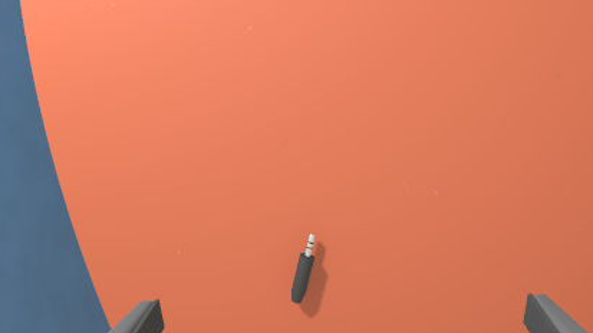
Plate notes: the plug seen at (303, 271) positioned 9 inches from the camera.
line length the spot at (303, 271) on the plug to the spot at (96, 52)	6 inches.
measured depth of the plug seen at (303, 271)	9 inches.
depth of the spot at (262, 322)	10 inches.
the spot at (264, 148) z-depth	9 inches.
